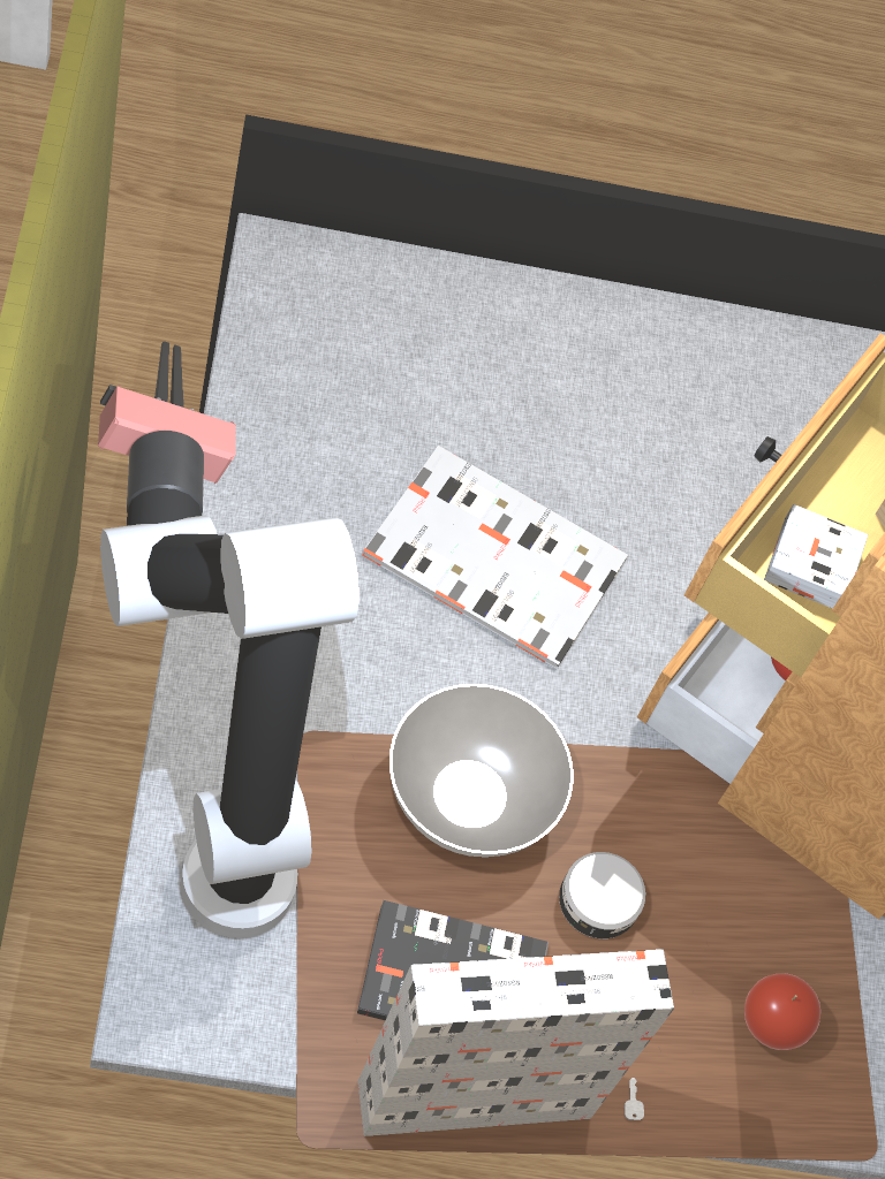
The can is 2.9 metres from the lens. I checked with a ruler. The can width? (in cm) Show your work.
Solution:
Depth ≈ 290.0 cm (from the question)
Edges: (565, 876), (639, 914)
Apparent size = sqrt((639 - 565)^2 + (914 - 876)^2) = 83 px
Focal length ≈ 2390 px
Actual size = depth * apparent size / focal length = 290.0 * 83 / 2390 = 10.1 cm
